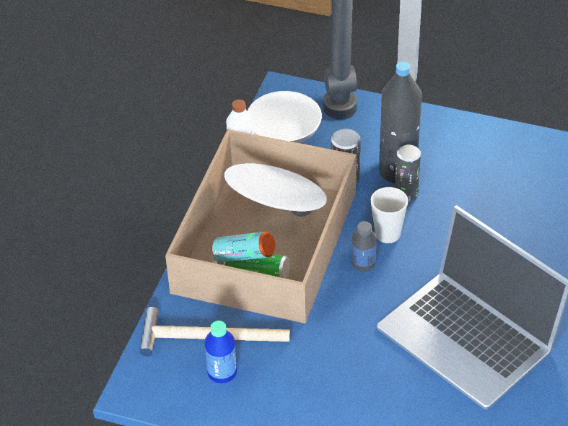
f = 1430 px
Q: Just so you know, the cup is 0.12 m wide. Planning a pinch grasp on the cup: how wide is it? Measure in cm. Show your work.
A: Actual size ≈ 12.0 cm (your figure)
So the width is 12.0 cm.
